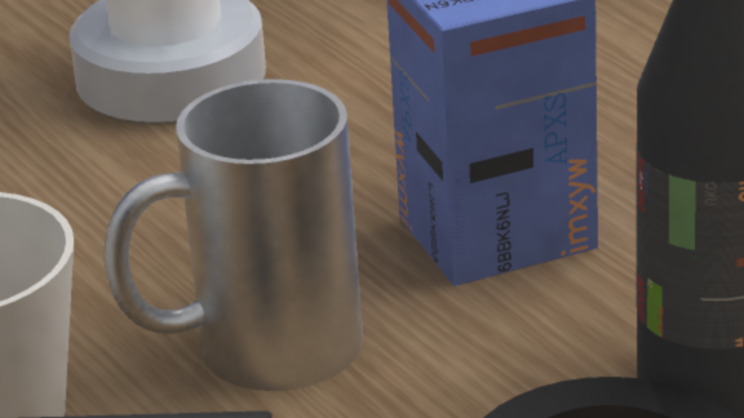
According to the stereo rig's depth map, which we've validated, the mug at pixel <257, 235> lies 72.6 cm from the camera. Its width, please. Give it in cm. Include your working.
Distance from the camera ≈ 72.6 cm (given)
Endpoints: (105, 247), (354, 229)
Span in pixels = √((354 - 105)² + (247 - 229)²) = 250 px
Focal length ≈ 2420 px
Actual span = distance from the camera · span in pixels / focal length = 72.6 · 250 / 2420 = 7.5 cm
